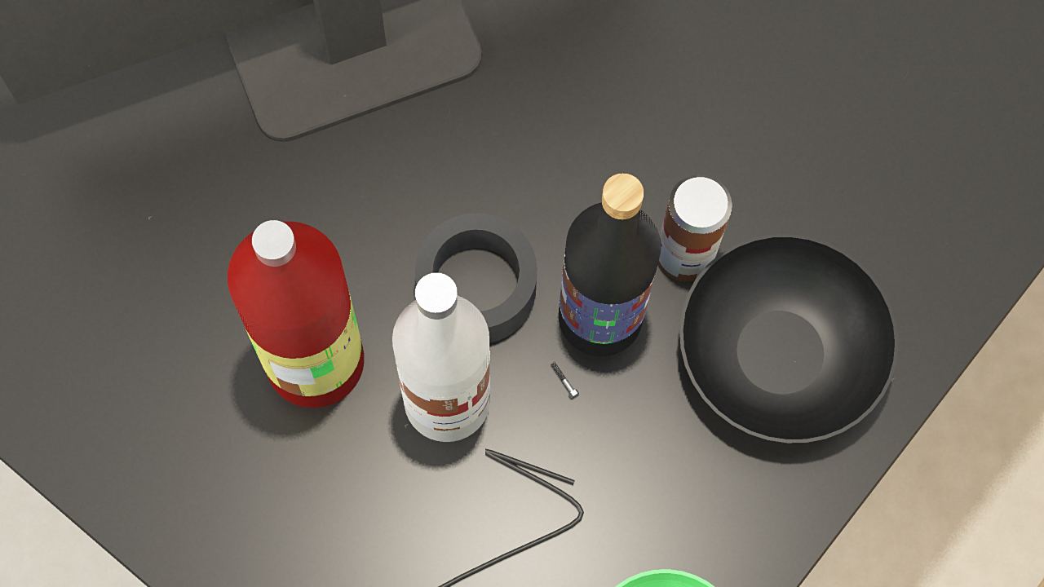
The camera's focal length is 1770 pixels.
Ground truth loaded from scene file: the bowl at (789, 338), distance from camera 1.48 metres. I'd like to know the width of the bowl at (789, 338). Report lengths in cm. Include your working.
Distance from the camera ≈ 148.0 cm (given)
Endpoints: (680, 338), (897, 338)
Apparent size = 897 - 680 = 217 px
Physical size = distance from the camera * apparent size / focal length = 148.0 * 217 / 1770 = 18.1 cm
